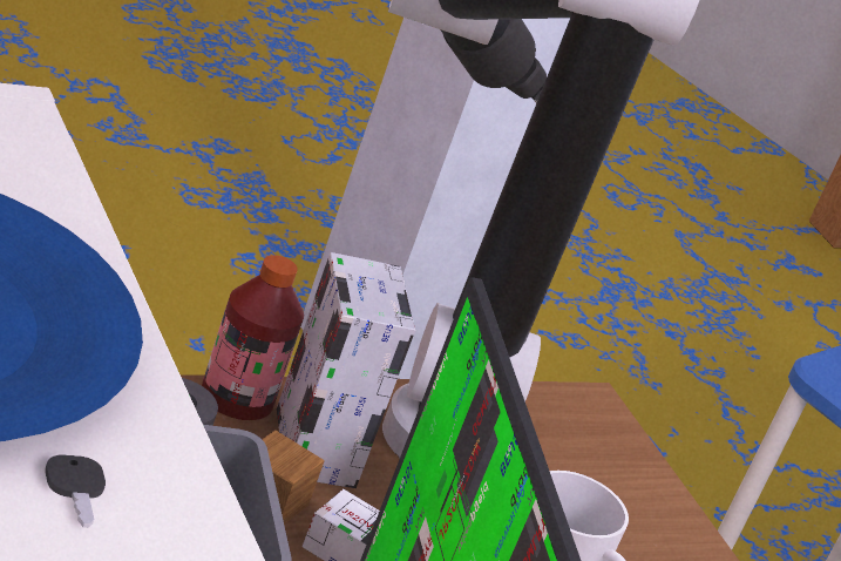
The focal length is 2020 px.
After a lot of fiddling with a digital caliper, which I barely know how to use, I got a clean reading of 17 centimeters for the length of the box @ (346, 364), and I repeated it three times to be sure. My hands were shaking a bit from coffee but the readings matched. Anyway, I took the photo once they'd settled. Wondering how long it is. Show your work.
True size ≈ 17.0 cm (given)
There's nothing to calculate: the length is 17.0 cm.
